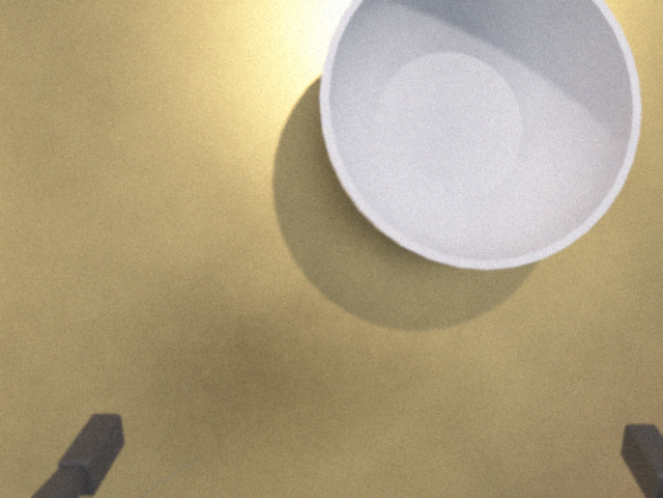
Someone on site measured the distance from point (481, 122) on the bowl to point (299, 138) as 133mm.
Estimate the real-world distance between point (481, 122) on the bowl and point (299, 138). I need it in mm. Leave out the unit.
133
